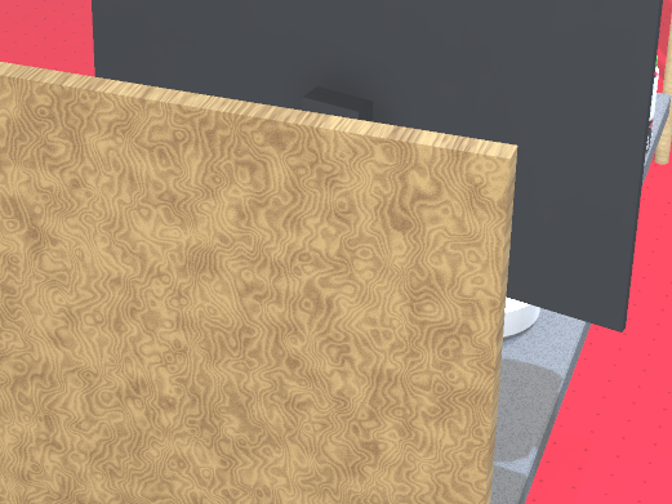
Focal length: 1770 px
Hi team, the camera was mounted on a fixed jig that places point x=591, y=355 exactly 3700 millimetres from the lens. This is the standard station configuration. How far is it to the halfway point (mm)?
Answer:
1850 millimetres.
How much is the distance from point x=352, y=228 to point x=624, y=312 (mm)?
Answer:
471 millimetres.
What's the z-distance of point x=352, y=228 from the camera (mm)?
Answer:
1481 millimetres.
